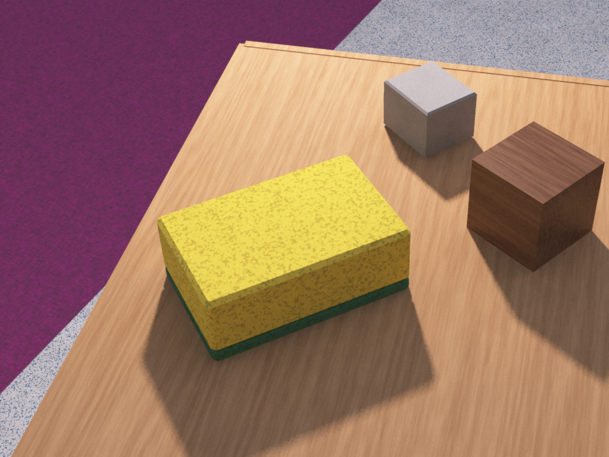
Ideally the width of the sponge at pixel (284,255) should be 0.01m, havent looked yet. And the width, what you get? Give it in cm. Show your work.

Depth: about 47.0 cm
Edges: (261, 182), (315, 323)
Apparent size = sqrt((315 - 261)^2 + (323 - 182)^2) = 151 px
Focal length: about 1060 px
Actual size = depth * apparent size / focal length = 47.0 * 151 / 1060 = 6.7 cm
